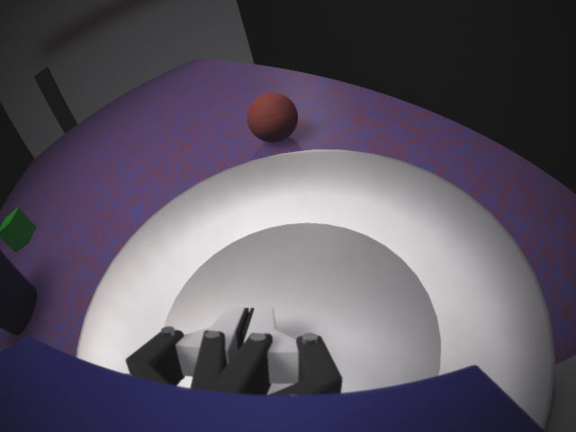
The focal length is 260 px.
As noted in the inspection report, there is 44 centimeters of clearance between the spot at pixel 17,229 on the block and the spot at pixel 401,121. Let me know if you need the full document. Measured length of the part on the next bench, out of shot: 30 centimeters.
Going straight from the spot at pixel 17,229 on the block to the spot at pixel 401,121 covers 44 centimeters.
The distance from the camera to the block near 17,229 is 19 centimeters.
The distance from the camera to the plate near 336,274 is 11 centimeters.
